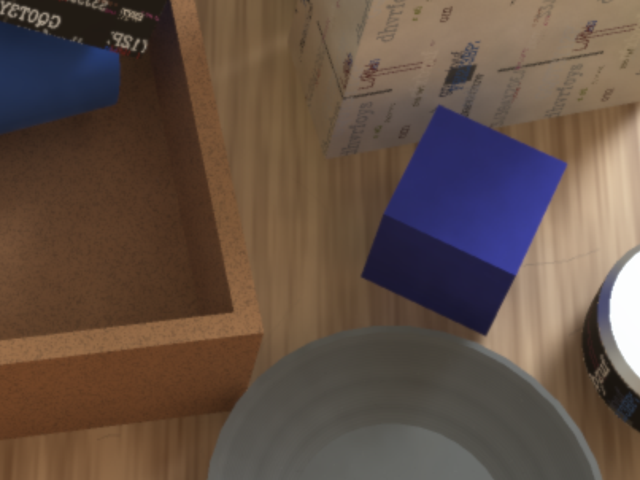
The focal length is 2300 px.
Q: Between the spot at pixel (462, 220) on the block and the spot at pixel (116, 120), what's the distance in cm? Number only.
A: 16.3
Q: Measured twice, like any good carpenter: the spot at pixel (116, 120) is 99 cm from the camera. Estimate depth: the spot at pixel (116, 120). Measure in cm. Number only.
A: 99
